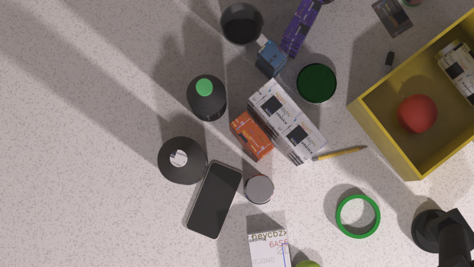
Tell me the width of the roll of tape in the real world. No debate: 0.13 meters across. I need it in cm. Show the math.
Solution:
True size ≈ 13.0 cm (given)
Answer: 13.0 cm
